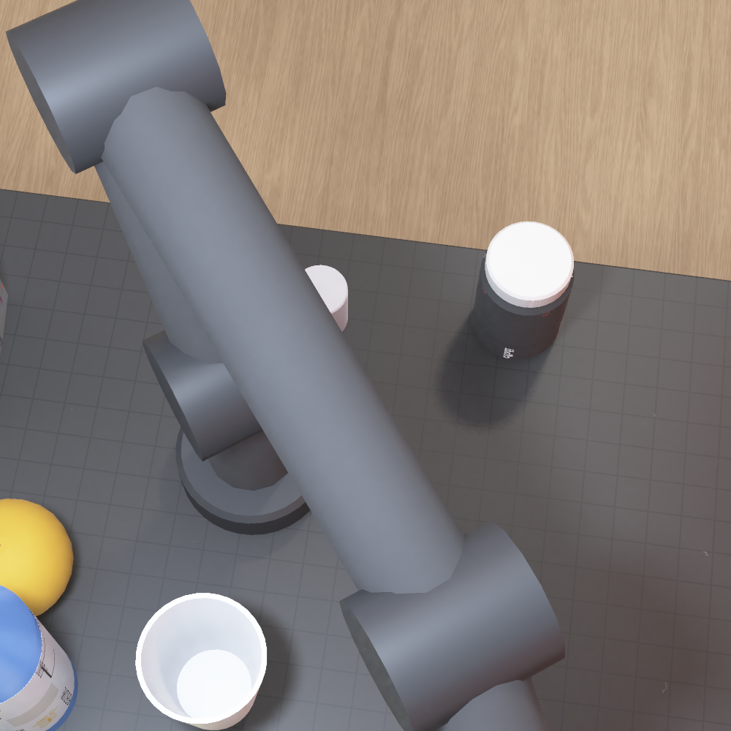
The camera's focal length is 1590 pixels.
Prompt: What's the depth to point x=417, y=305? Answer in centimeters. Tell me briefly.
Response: In camera coordinates, point x=417, y=305 has a depth of 111.6cm.

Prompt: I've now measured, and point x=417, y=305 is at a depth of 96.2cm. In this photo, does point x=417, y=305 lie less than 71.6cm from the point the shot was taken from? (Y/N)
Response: N.

